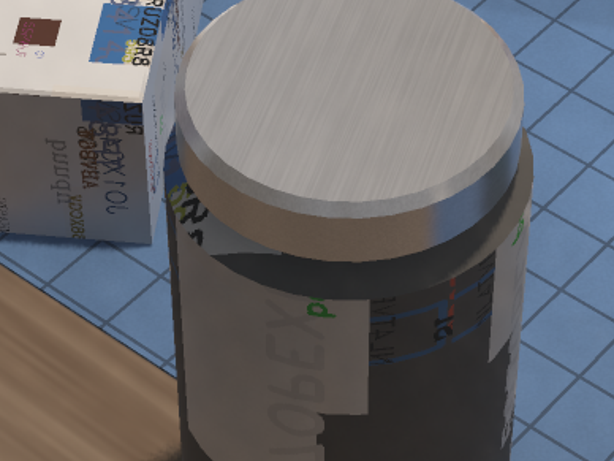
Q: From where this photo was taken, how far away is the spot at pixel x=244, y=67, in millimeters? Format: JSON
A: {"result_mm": 464}
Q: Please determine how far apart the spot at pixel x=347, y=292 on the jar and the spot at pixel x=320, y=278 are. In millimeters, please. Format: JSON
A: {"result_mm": 5}
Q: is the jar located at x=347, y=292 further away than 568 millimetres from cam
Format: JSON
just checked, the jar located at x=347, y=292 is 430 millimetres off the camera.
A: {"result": false}
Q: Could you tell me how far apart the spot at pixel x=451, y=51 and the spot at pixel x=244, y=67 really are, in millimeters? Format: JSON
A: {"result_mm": 36}
